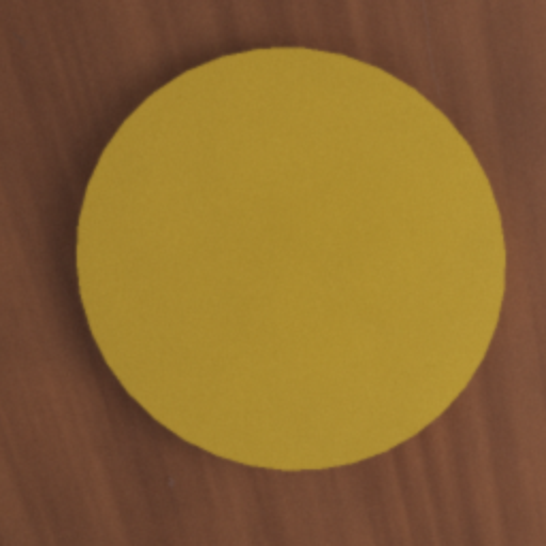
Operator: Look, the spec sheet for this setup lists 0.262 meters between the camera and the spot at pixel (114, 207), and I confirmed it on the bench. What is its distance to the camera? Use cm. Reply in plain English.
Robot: Seen from the camera, the spot at pixel (114, 207) lies at a depth of 26.2cm.
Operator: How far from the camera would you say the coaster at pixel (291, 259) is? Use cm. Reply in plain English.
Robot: The camera is separated from the coaster at pixel (291, 259) by 25.9cm.
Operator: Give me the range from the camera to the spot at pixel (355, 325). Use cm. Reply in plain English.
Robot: The camera is separated from the spot at pixel (355, 325) by 26.1cm.
